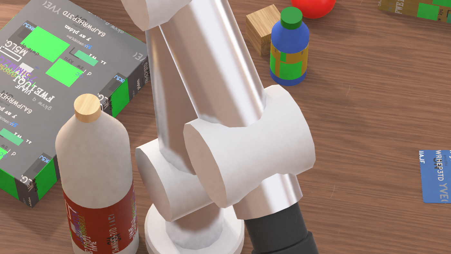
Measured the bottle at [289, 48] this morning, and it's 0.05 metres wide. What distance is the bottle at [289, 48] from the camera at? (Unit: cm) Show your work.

True span = 5.0 cm (given)
Opposite edges: (270, 45), (307, 47)
Span in pixels = √((307 − 270)² + (47 − 45)²) = 37 px
Focal length ≈ 1410 px
Depth = focal length × true span ÷ span in pixels = 1410 × 5.0 ÷ 37 = 190.5 cm
